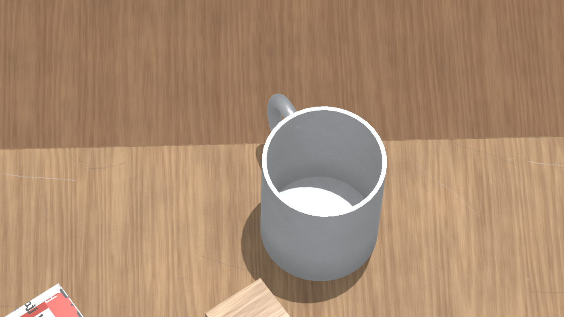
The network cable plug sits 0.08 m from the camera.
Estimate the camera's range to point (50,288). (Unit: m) 1.36 m.
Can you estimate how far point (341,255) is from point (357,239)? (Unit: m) 0.02 m.
